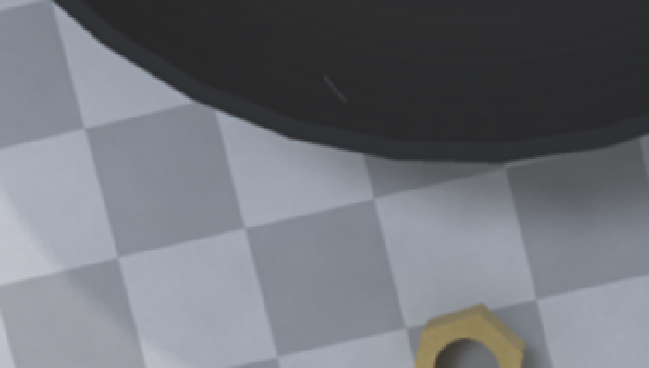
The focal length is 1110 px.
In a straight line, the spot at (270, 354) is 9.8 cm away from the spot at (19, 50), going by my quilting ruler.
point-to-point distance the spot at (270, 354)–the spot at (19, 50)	9.8 cm
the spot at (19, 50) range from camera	28.9 cm
